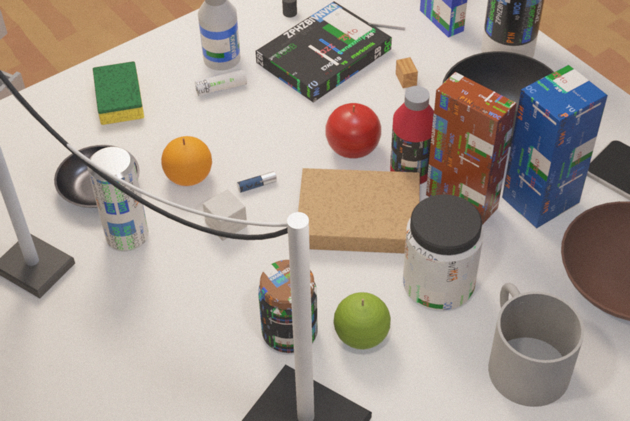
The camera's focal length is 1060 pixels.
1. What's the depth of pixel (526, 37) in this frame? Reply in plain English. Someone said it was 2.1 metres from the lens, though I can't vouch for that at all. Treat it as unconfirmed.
Relative to the camera, pixel (526, 37) sits at a depth of 1.465 metres.
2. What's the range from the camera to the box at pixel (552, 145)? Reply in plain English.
Seen from the camera, the box at pixel (552, 145) lies at a depth of 1.198 metres.
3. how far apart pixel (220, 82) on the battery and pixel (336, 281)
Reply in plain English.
From pixel (220, 82) on the battery to pixel (336, 281) it is 0.366 metres.
